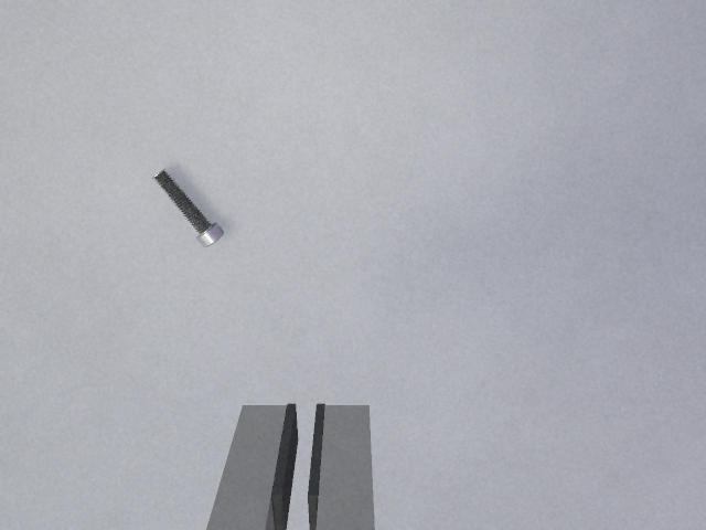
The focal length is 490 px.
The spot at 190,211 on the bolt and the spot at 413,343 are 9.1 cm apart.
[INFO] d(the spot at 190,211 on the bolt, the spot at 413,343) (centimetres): 9.1
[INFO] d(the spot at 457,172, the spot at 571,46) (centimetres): 4.6
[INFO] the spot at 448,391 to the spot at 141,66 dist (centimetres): 15.3
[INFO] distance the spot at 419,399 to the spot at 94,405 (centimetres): 13.1
